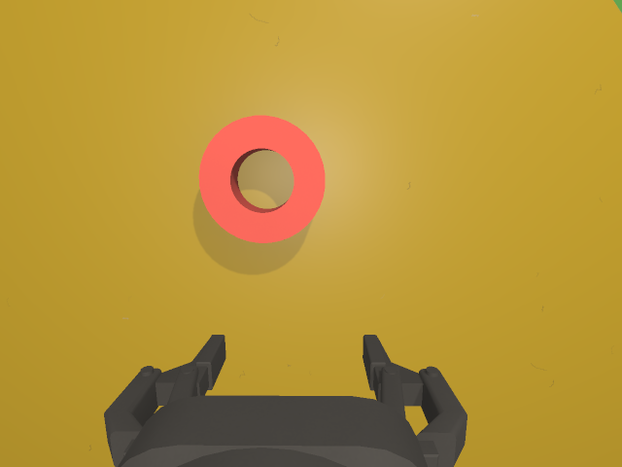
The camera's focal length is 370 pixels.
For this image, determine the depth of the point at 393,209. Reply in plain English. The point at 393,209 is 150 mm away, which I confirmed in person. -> The camera sees the point at 393,209 at a depth of 150 mm.
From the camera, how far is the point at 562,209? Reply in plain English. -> The point at 562,209 sits 150 mm from the camera.
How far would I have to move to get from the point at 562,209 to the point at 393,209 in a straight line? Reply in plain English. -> As the crow flies, the point at 562,209 to the point at 393,209 is 69 mm.
